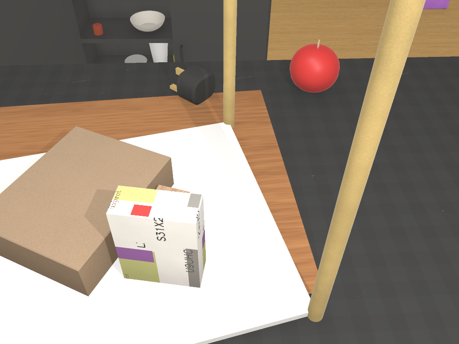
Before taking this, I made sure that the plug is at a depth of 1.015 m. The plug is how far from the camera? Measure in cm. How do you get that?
Depth ≈ 101.5 cm (as stated)
So the depth is 101.5 cm.
